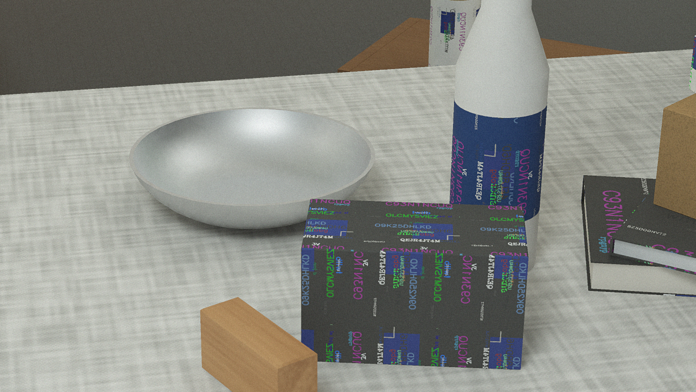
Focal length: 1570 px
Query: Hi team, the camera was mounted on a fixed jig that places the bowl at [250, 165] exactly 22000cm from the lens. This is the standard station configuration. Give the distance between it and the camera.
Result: That 22000cm doesn't fit this picture. I'd estimate 118cm.
